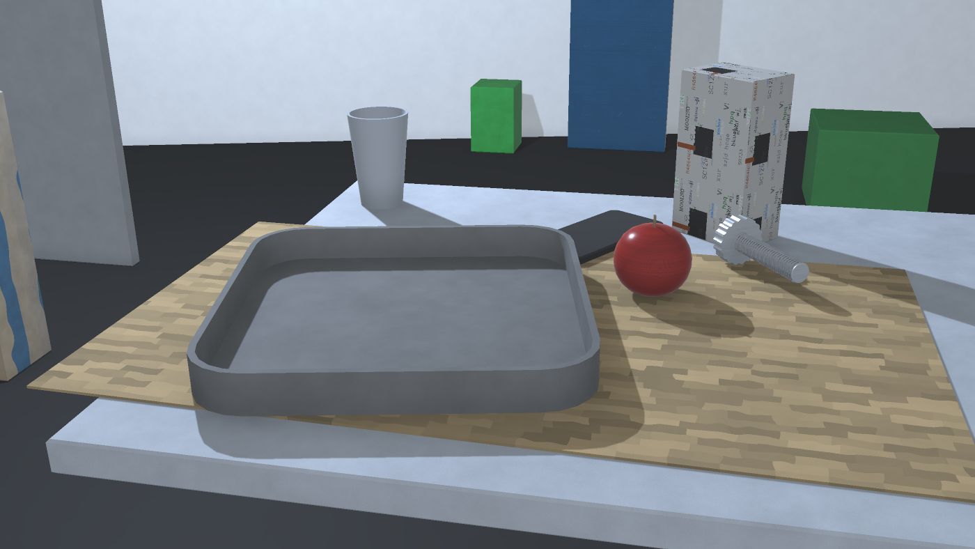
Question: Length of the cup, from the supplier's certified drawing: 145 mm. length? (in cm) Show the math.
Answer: Physical size ≈ 14.5 cm (as stated)
There's nothing to calculate: the length is 14.5 cm.
